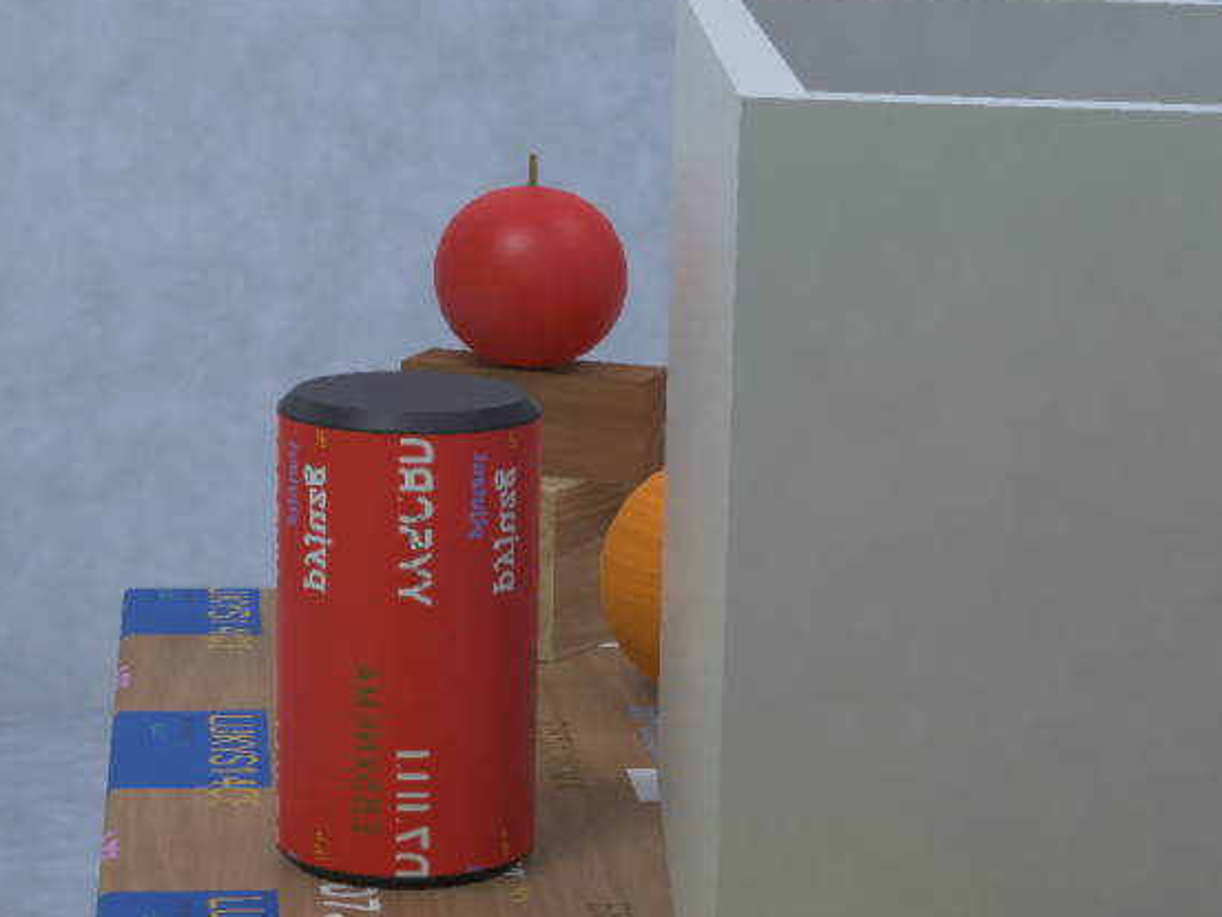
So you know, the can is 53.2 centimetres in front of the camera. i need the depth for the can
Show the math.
Distance = 53.2 cm (as stated)
There's nothing to calculate: the depth is 53.2 cm.
